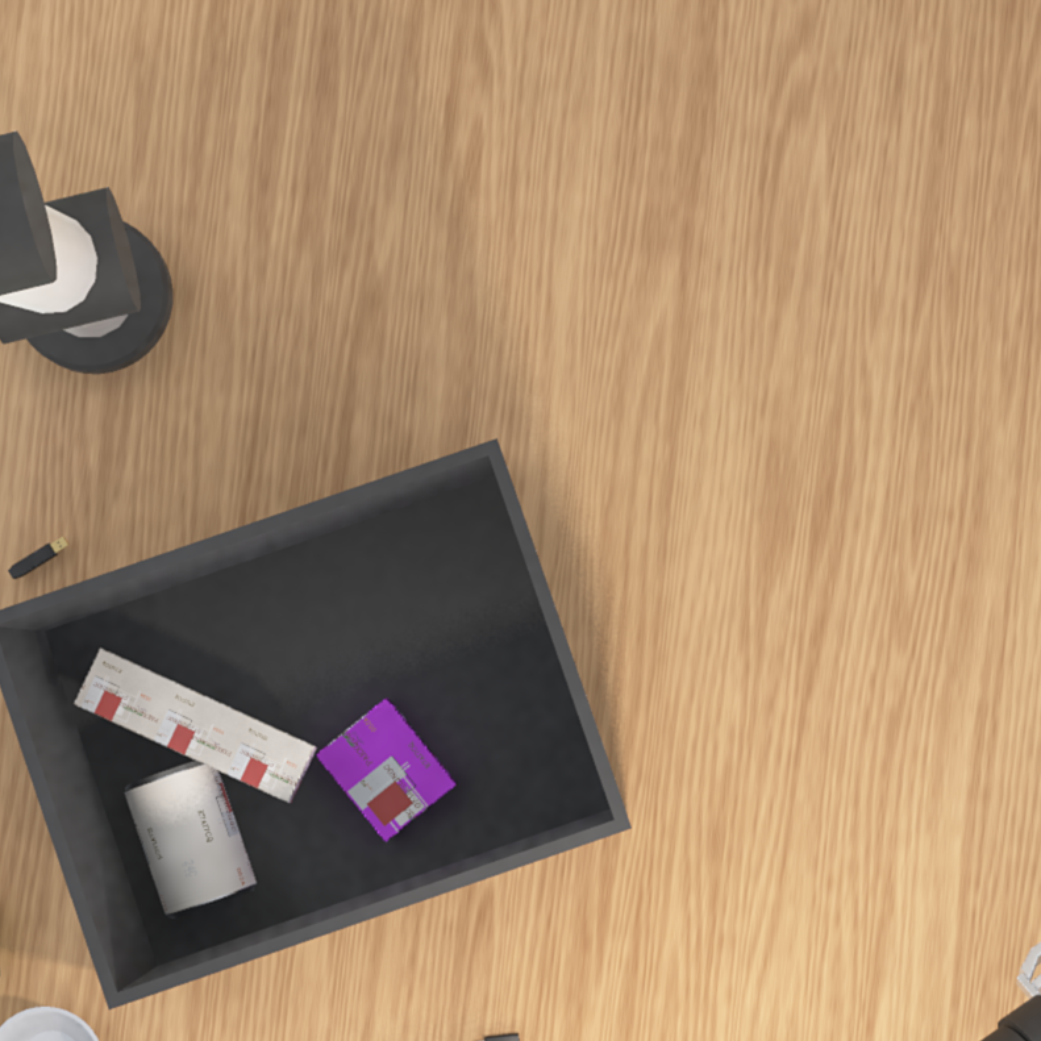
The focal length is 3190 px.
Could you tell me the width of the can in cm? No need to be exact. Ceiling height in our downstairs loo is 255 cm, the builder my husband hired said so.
Around 7 cm across.
